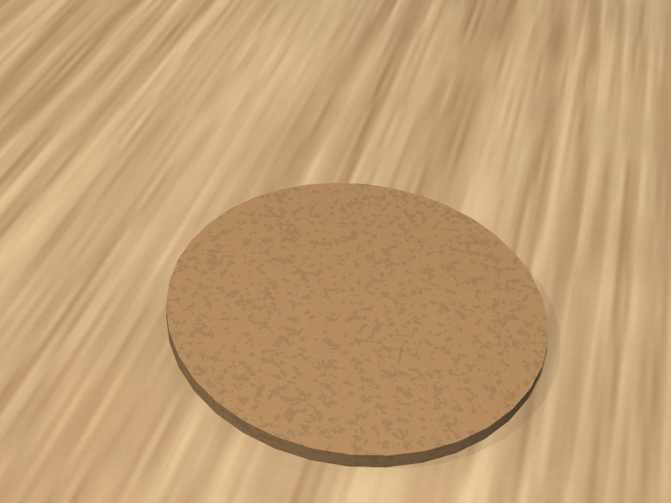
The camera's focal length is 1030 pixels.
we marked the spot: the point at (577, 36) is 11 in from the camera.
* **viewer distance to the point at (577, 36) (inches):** 11
